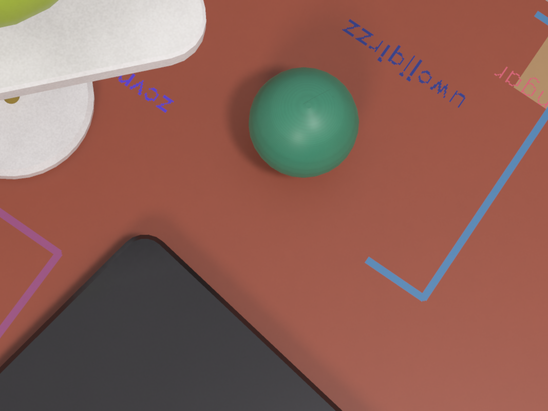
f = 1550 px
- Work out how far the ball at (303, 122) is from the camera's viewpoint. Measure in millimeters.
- roughly 539 mm
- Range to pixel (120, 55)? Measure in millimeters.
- roughly 437 mm
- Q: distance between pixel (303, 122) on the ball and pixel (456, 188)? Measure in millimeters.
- roughly 73 mm
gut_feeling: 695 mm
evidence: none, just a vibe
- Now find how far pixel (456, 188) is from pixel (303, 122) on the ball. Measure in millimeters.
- roughly 73 mm
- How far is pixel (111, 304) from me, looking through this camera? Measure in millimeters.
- roughly 545 mm
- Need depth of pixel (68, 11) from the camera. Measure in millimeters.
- roughly 440 mm
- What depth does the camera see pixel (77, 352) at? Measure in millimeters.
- roughly 540 mm
